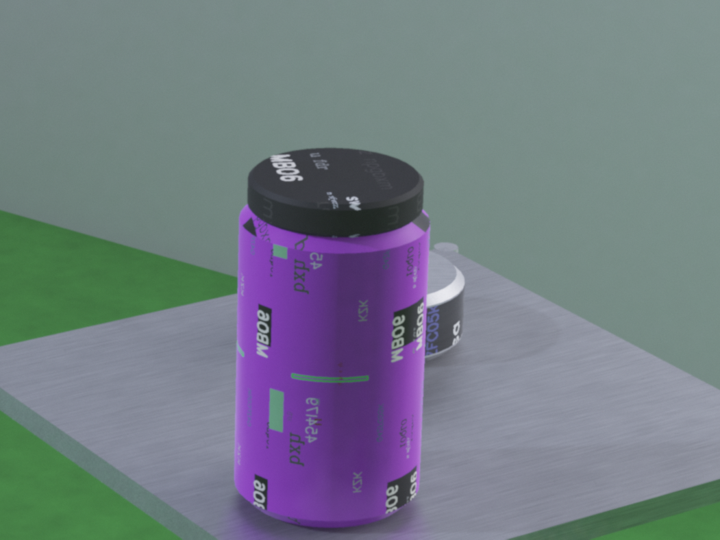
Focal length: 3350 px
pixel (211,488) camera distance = 4.9 feet
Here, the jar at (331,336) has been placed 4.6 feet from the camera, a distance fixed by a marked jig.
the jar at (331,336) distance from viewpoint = 4.6 feet
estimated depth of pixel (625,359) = 5.3 feet
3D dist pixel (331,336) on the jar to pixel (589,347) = 0.9 feet
